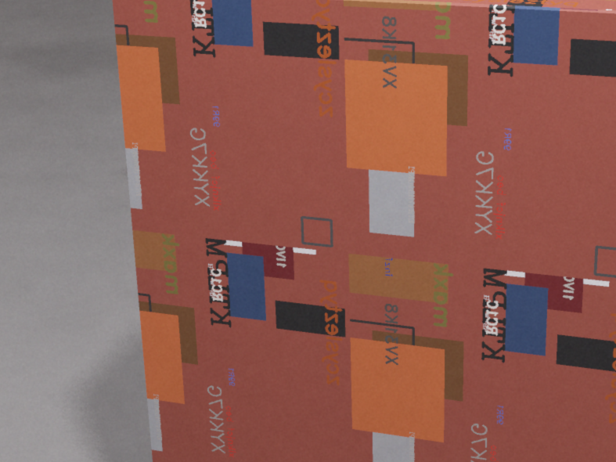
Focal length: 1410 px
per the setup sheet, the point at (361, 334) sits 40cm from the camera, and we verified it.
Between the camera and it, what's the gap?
40cm.

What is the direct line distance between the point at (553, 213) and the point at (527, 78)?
3.7cm.

